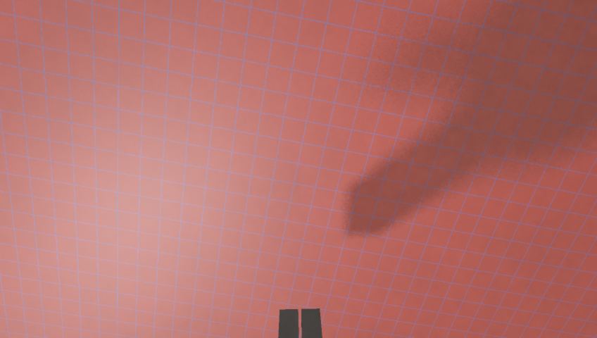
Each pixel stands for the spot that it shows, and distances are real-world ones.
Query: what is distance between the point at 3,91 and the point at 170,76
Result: Straight line: 6.3 cm.
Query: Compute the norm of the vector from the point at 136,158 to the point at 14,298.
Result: It comes to 9.9 cm.
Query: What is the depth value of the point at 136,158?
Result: The depth is 14.7 cm.
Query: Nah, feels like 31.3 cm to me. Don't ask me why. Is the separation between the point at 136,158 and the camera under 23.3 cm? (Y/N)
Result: Y
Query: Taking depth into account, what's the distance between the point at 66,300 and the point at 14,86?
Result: About 10 cm apart.
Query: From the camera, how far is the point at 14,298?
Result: Approximately 17.5 cm.
